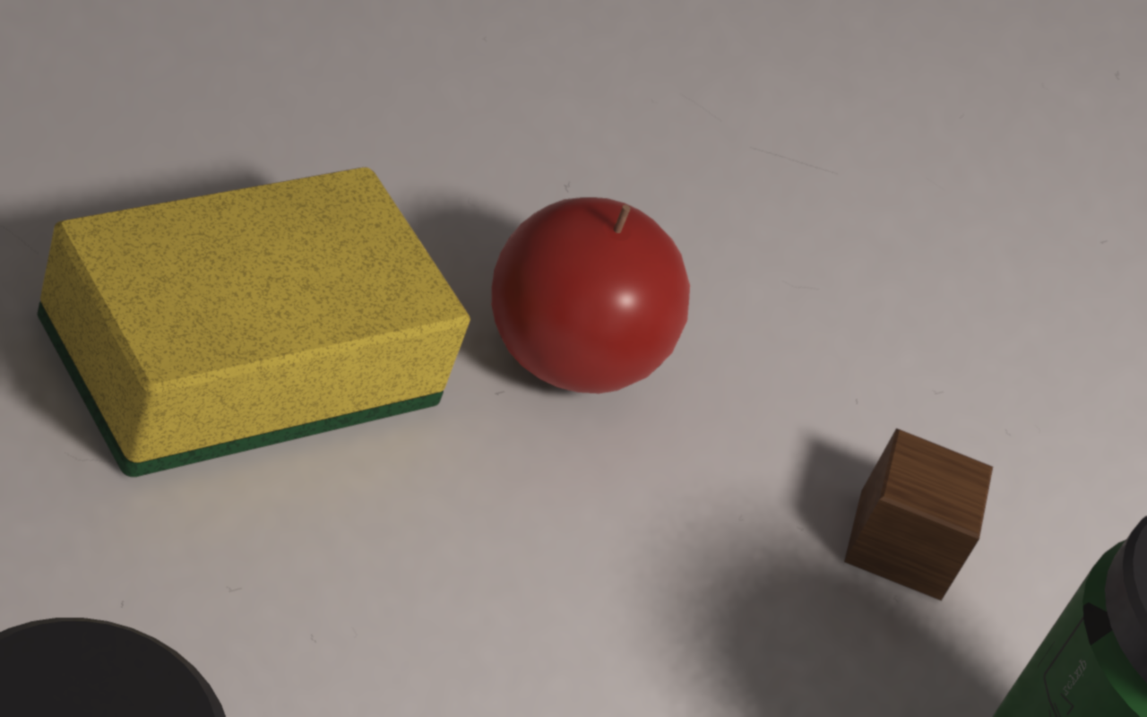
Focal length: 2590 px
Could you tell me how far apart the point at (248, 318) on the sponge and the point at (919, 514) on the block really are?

21.7 centimetres.

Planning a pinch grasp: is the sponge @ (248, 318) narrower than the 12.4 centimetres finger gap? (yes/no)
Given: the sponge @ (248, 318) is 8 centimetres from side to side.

Yes.

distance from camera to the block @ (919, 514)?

80.5 centimetres.

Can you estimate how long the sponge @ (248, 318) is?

11.8 centimetres.

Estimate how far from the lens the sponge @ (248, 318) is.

77 centimetres.

